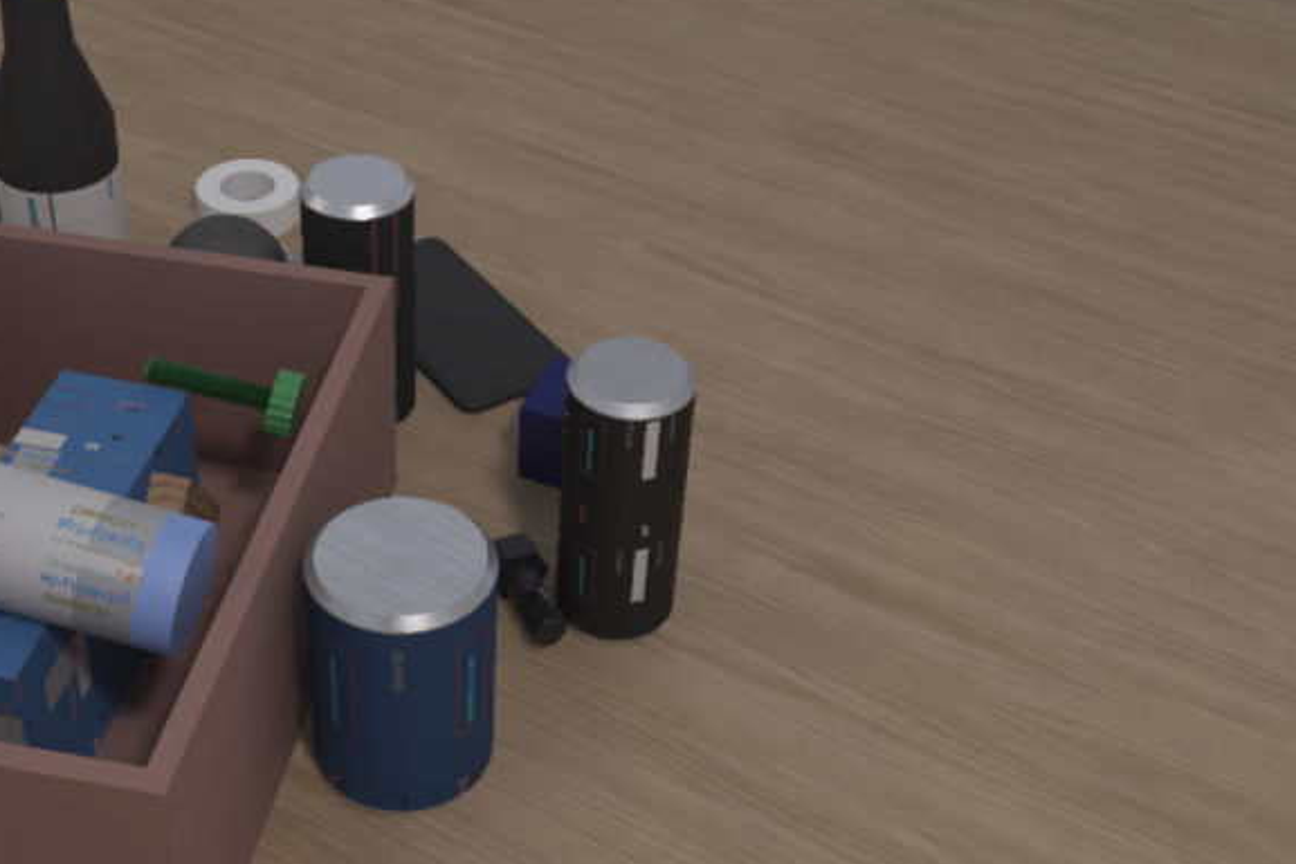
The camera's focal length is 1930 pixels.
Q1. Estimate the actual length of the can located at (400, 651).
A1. About 0.125 m

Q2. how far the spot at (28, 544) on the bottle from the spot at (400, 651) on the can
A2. About 0.14 m

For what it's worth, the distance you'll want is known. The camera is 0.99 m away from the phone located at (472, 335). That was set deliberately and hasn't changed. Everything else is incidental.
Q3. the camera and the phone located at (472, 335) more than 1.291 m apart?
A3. Nope

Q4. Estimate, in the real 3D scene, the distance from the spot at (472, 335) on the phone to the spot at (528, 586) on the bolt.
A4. About 0.198 m

